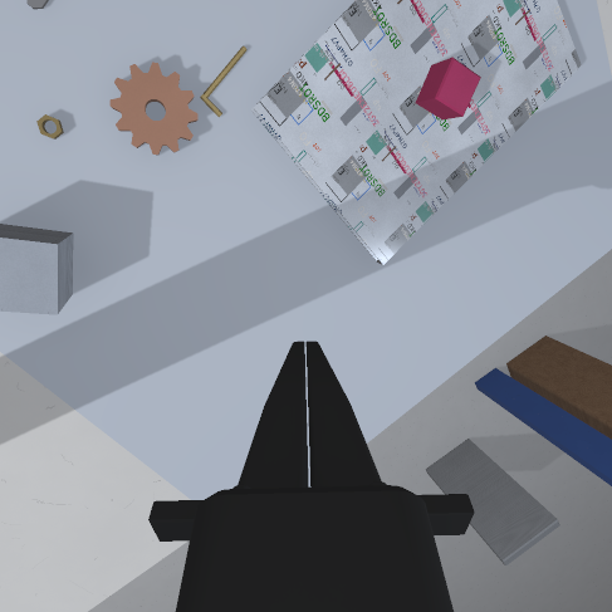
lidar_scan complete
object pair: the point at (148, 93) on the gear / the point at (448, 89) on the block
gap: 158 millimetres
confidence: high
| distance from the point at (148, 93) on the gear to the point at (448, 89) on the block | 158 millimetres |
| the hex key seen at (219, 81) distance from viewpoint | 215 millimetres |
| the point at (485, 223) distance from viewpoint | 299 millimetres |
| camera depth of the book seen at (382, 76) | 234 millimetres |
